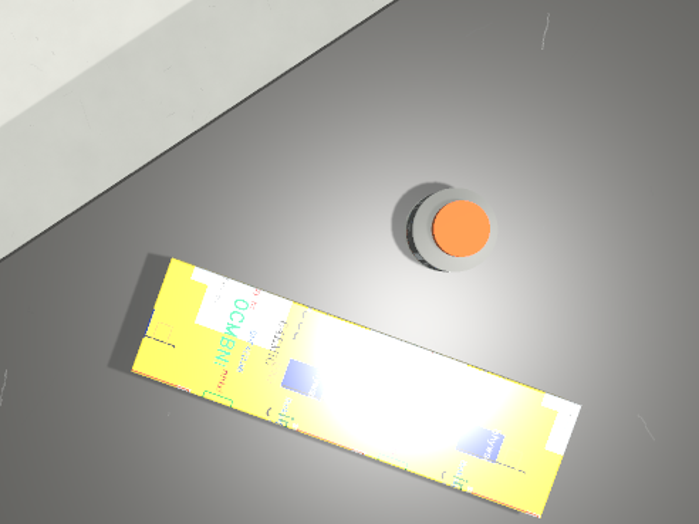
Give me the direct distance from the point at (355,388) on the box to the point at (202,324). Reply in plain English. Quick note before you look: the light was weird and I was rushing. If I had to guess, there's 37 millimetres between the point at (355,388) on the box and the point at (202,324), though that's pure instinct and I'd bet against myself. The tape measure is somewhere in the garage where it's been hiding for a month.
As the crow flies, the point at (355,388) on the box to the point at (202,324) is 91 millimetres.
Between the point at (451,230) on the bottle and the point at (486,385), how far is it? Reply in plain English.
From the point at (451,230) on the bottle to the point at (486,385) it is 92 millimetres.
